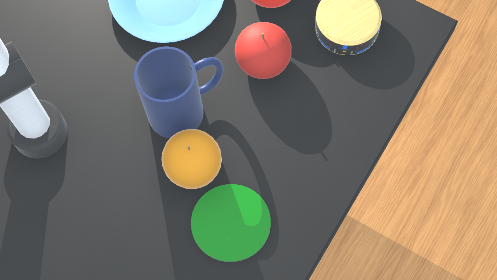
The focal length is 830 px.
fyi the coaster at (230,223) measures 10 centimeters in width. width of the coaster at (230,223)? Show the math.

True span: about 10.0 cm (from the question)
No estimate is needed, so the answer is 10.0 cm.
